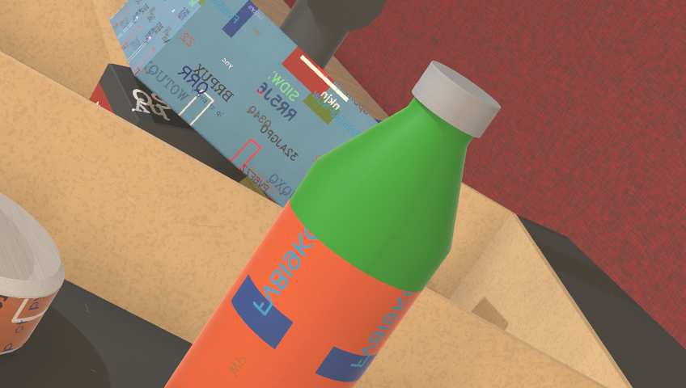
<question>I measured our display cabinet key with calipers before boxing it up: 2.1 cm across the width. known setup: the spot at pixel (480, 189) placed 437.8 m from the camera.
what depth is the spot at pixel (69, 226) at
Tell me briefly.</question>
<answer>58.9 cm, roughly.</answer>
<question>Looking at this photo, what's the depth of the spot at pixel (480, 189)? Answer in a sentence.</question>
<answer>437.8 m can't be right. It looks like about 437.8 cm.</answer>
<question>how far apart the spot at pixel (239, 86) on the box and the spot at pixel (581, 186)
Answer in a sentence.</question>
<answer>It comes to 350.2 cm.</answer>
